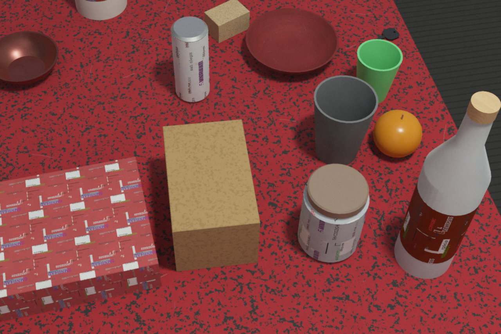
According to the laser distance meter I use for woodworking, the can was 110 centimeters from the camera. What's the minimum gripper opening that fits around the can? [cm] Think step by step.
Depth ≈ 110.0 cm (your figure)
Endpoints: (173, 59), (208, 58)
Size in pixels = √((208 − 173)² + (59 − 58)²) = 35 px
Focal length ≈ 730 px
Physical size = depth × size in pixels ÷ focal length = 110.0 × 35 ÷ 730 = 5.3 cm
